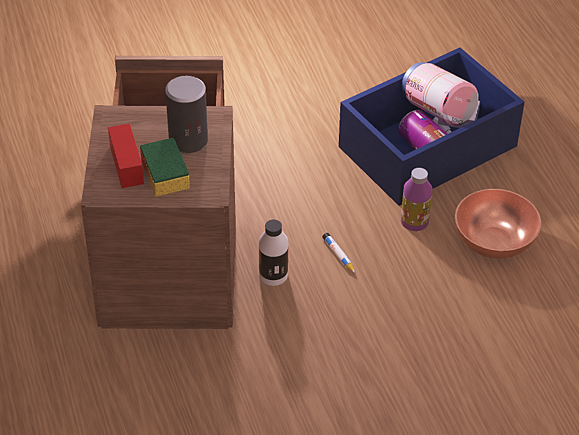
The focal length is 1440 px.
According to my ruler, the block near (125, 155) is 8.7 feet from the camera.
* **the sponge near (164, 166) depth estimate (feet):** 8.7
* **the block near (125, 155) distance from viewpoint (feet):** 8.7
